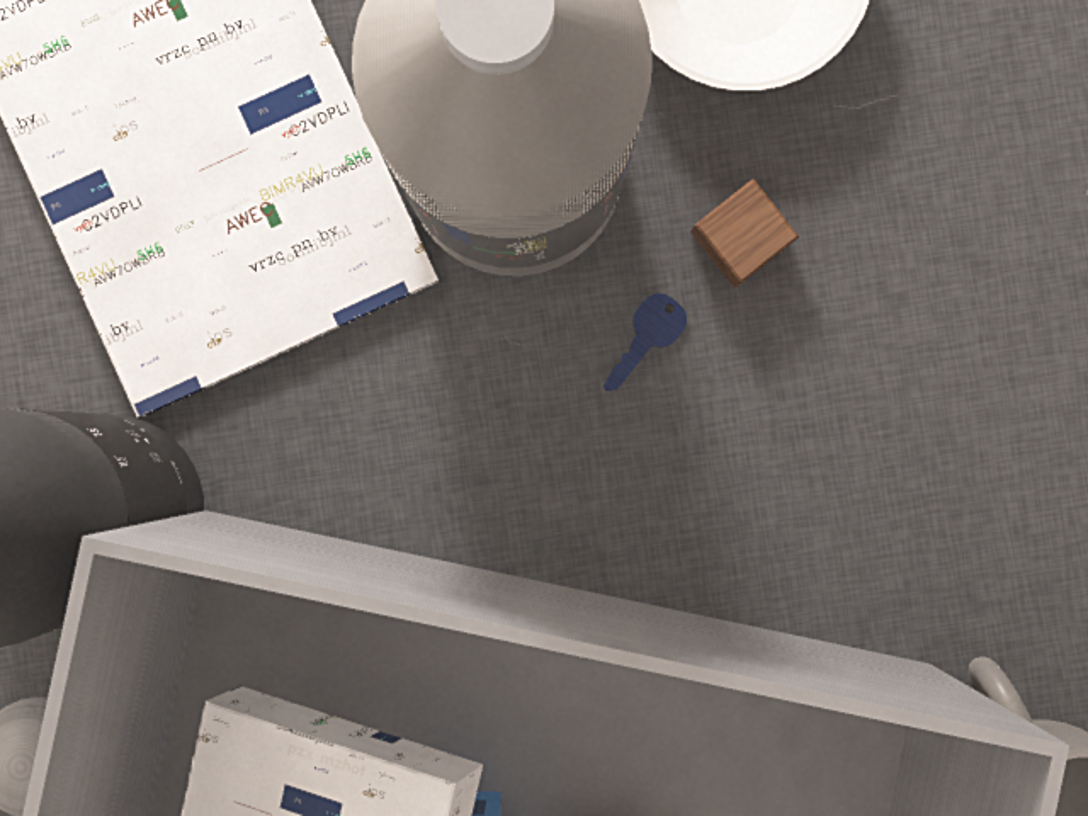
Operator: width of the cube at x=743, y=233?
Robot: Around 32 mm
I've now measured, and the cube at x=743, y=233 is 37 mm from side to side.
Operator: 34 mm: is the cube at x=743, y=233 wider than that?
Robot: Yes
